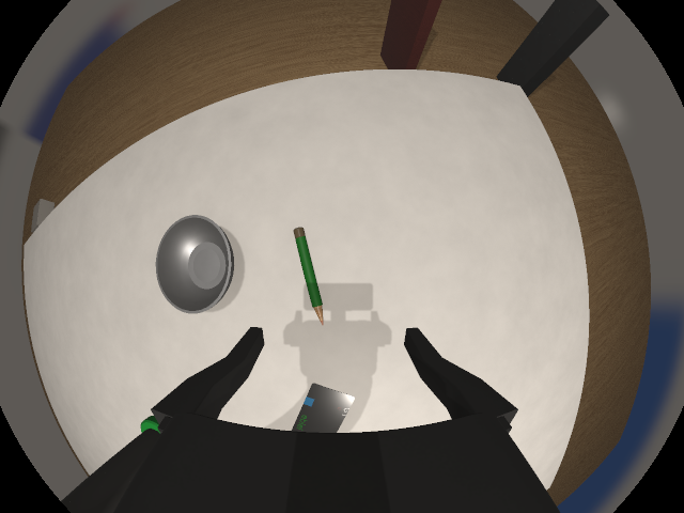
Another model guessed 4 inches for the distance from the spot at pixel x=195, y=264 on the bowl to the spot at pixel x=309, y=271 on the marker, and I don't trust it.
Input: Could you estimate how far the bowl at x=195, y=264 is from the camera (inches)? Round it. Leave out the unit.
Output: 10
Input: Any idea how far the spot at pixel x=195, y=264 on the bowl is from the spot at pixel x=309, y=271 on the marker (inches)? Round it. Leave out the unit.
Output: 6
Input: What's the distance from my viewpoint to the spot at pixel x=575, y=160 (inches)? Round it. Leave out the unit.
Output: 45
